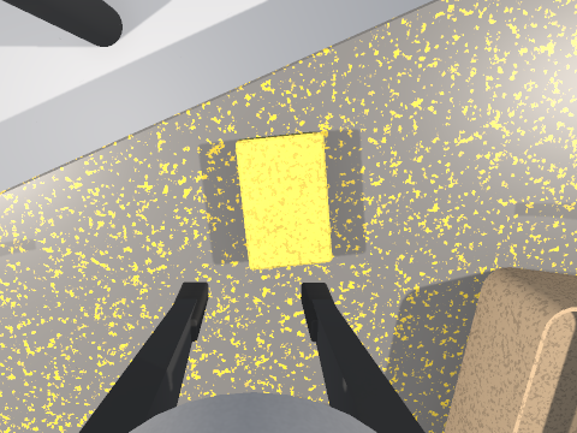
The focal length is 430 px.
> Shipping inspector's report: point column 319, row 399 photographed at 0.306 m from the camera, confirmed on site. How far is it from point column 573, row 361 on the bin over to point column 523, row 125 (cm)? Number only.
16.9
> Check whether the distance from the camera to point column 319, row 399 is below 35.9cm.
yes
